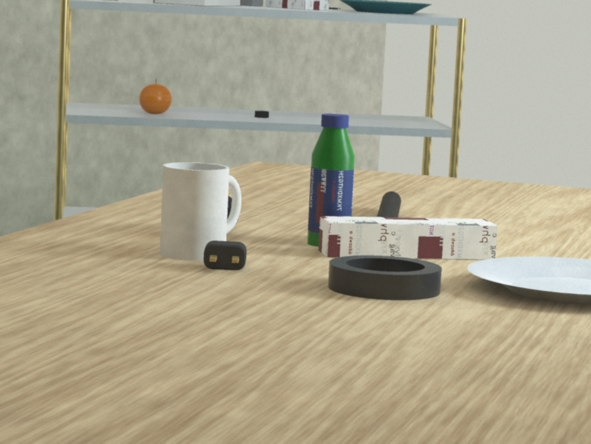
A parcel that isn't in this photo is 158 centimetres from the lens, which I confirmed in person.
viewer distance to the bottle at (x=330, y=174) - 192 centimetres
